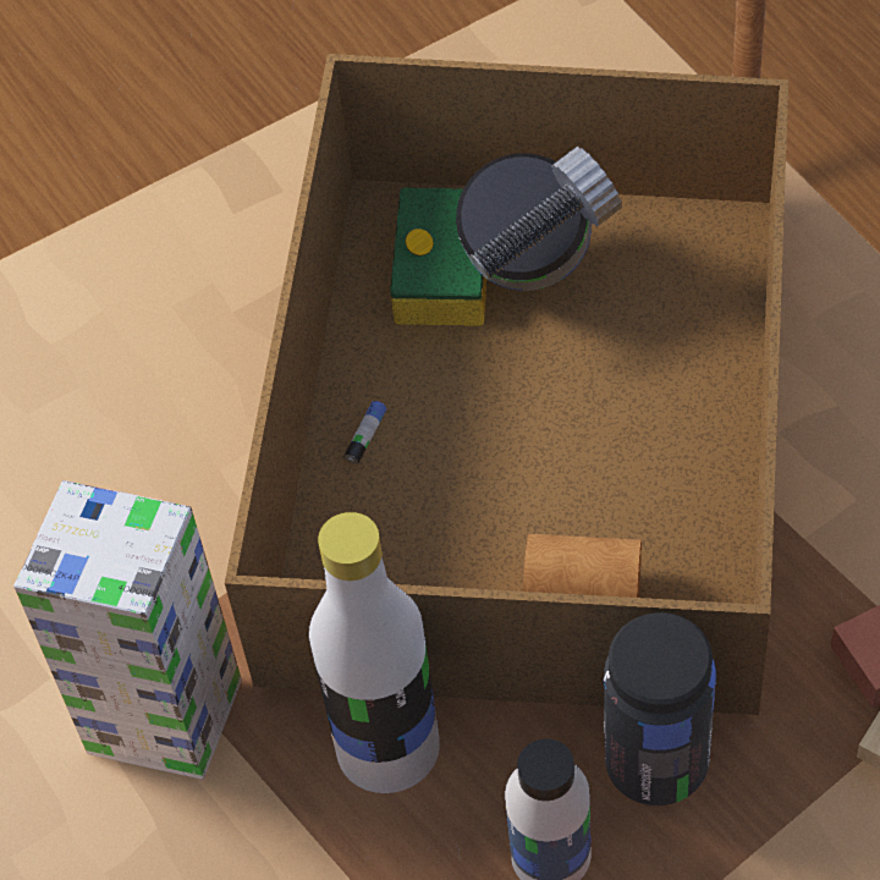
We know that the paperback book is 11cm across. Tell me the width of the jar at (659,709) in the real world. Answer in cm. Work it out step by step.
Depth ≈ 121.2 cm
Edges: (605, 709), (713, 709)
Size in pixels = 713 - 605 = 108 px
Focal length ≈ 2240 px
True size = depth × size in pixels / focal length = 121.2 × 108 / 2240 = 5.8 cm
